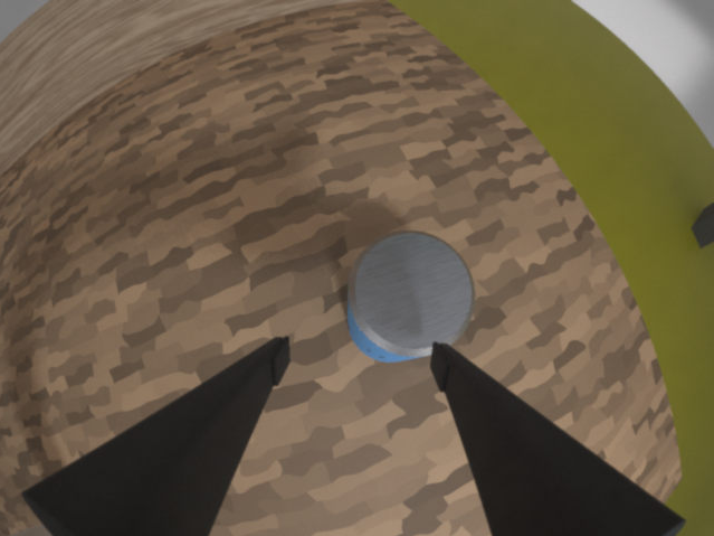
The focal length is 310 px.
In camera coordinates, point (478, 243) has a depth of 12 inches.
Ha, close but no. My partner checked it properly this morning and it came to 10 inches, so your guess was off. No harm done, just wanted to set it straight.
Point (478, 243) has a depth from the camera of 10 inches.
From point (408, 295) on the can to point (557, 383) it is 7 inches.
